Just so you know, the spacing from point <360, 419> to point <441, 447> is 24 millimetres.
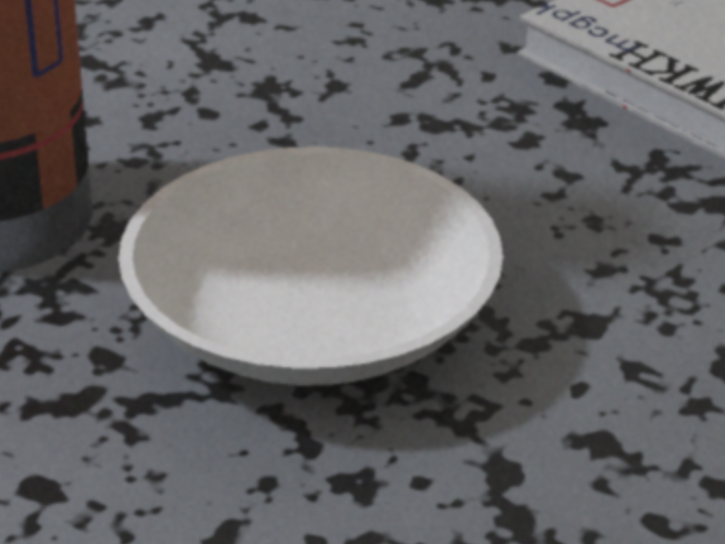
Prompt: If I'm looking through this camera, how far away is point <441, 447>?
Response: It's 508 millimetres away.

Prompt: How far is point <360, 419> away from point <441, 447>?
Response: Using the given value, 24 millimetres.

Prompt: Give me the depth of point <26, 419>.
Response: It's 516 millimetres away.

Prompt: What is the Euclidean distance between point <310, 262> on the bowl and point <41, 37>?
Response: I get 102 millimetres.

